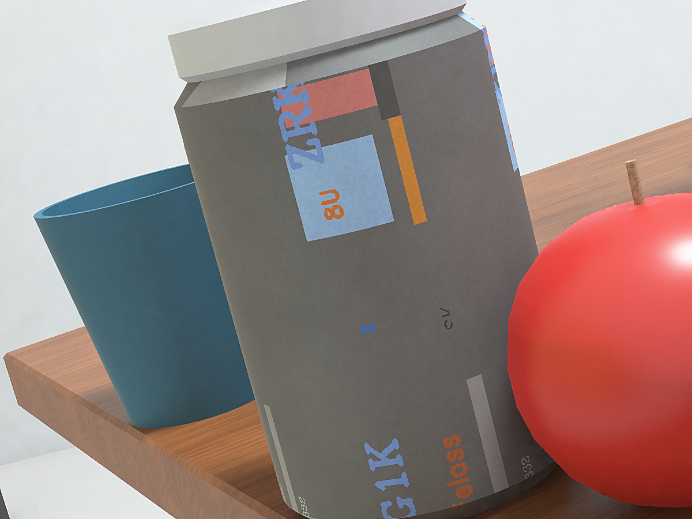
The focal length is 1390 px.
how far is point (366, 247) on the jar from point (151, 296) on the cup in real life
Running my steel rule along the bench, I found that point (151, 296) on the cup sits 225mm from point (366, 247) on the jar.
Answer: 225mm
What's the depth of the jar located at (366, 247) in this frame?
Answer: ~447mm
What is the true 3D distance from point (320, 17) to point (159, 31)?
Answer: ~3250mm
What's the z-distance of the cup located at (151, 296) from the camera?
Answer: ~649mm
